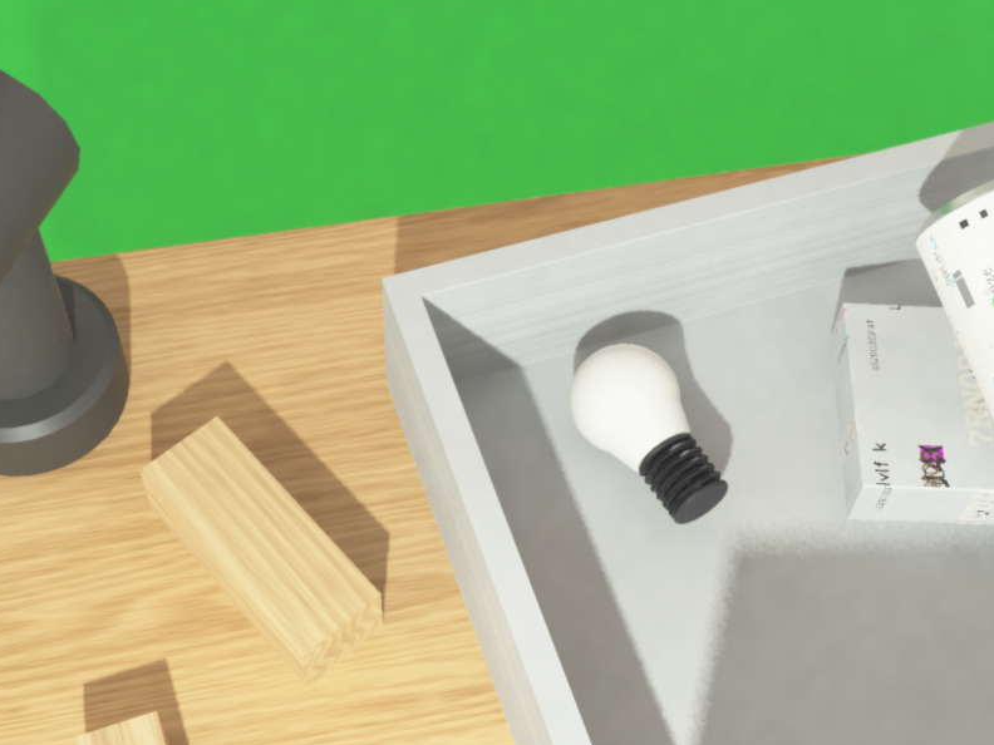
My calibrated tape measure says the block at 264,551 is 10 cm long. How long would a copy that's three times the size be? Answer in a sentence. It works out to 30 cm.
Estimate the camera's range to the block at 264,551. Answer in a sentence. It's 59.2 cm away.
